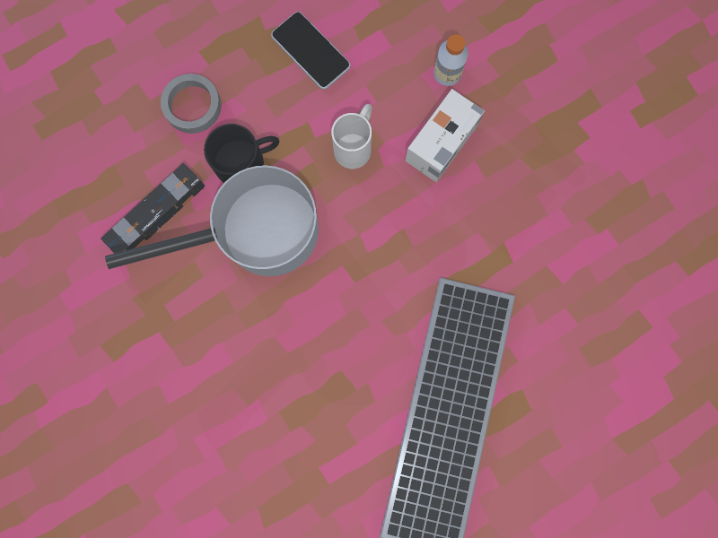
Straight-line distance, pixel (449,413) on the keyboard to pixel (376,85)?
About 23.2 inches
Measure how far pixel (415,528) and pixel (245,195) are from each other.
About 24.5 inches
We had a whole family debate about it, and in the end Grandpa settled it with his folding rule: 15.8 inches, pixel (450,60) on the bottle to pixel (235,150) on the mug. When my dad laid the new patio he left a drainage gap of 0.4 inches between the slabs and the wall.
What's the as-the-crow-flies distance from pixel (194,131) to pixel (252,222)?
About 7.7 inches
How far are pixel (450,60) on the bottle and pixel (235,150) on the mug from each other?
15.8 inches
